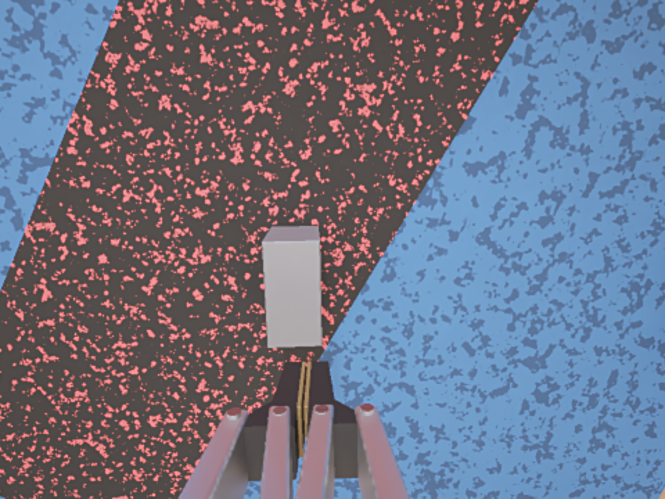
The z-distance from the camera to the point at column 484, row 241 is 25 centimeters.
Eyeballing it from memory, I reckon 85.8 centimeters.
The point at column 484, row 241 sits 25 centimeters from the camera.
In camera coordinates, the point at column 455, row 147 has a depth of 23.5 centimeters.
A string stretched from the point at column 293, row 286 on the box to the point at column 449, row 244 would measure 11.8 centimeters.
